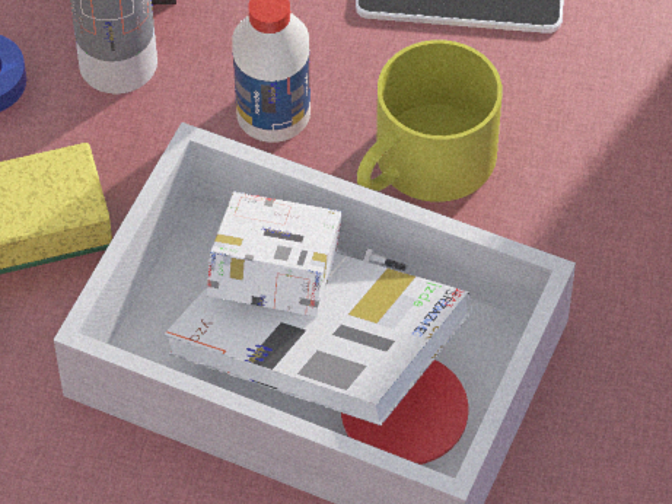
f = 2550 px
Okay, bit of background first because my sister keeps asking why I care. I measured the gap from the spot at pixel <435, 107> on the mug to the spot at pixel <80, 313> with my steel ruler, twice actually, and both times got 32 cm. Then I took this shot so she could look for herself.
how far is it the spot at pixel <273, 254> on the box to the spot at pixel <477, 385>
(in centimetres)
~16 centimeters
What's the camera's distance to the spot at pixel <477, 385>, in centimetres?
~166 centimeters
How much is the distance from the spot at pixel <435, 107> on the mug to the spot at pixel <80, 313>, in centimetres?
32 centimeters
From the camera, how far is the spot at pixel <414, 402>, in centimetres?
~165 centimeters
